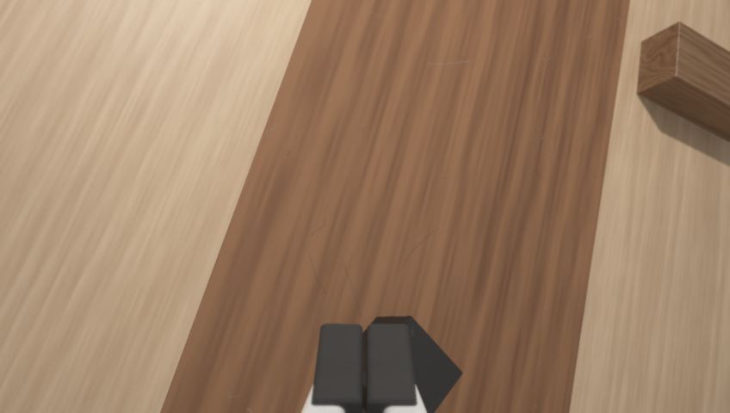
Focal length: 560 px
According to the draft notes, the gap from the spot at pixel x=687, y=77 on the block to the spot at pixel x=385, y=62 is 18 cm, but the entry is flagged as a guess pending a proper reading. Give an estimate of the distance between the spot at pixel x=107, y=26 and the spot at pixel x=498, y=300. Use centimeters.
23.1 cm.

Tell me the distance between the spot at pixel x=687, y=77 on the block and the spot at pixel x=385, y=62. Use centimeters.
20.2 cm.

